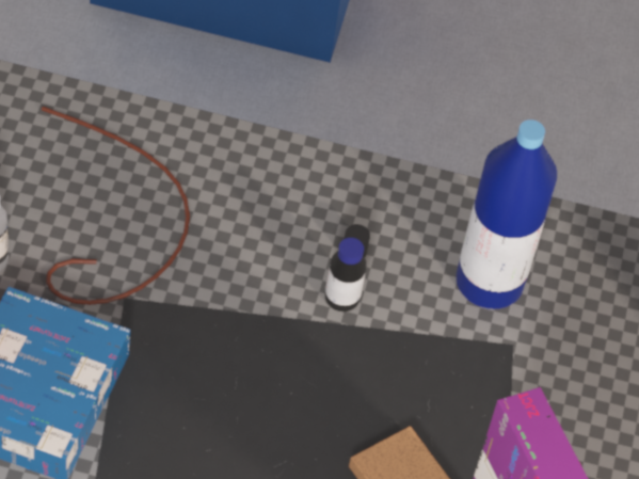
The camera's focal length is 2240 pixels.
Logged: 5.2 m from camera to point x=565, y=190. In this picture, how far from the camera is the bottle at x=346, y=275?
Measured from the camera, the bottle at x=346, y=275 is 3.54 m away.

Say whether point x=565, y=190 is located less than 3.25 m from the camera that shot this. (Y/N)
N

